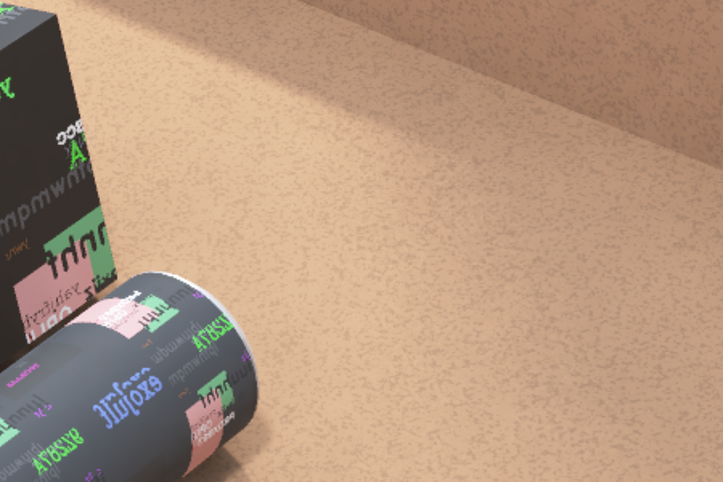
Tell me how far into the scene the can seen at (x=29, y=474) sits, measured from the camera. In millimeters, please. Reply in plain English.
In camera coordinates, the can seen at (x=29, y=474) has a depth of 890 mm.
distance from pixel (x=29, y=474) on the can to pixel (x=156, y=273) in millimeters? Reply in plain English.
Measured point to point, pixel (x=29, y=474) on the can and pixel (x=156, y=273) are 86 mm apart.
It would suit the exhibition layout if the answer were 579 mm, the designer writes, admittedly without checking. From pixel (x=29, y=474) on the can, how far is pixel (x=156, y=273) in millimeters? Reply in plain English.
Measured in 3D, the distance from pixel (x=29, y=474) on the can to pixel (x=156, y=273) is 86 mm.
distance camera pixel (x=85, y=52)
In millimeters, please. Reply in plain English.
Relative to the camera, pixel (x=85, y=52) sits at a depth of 1140 mm.
